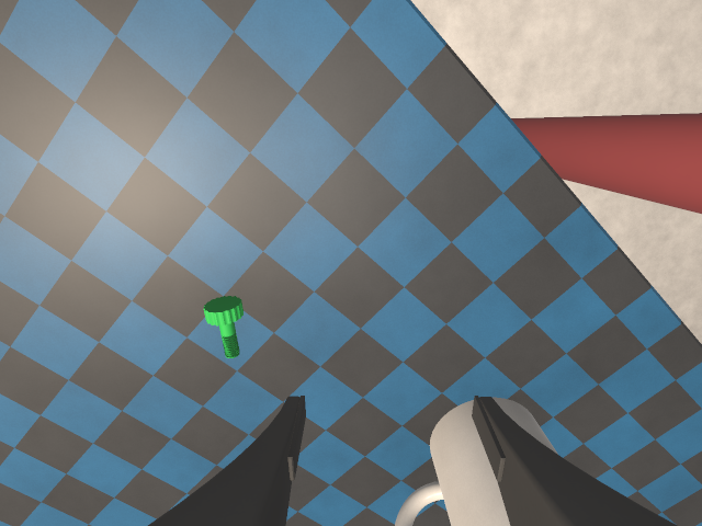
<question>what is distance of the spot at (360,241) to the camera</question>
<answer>Around 19.1 cm.</answer>
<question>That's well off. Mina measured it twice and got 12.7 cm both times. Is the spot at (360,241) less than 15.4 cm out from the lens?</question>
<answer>Yes.</answer>
